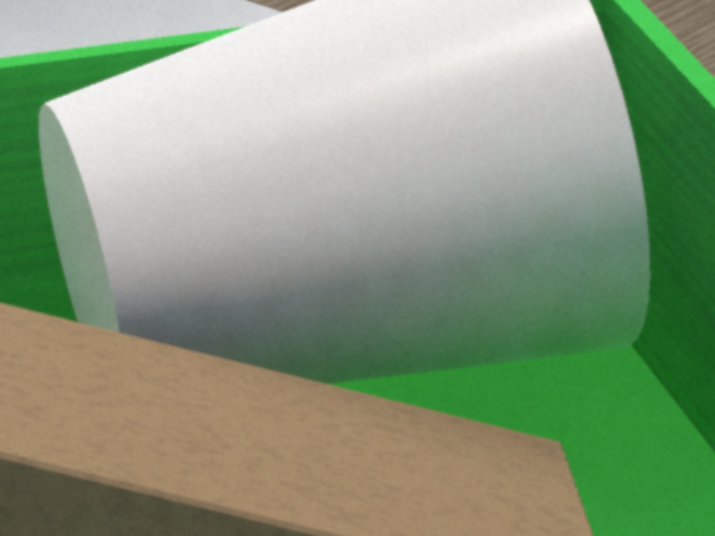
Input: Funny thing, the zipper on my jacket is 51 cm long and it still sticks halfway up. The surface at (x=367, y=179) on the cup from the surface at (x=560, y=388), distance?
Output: 11.5 cm
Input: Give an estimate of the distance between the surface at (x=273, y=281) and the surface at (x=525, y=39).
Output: 6.3 cm
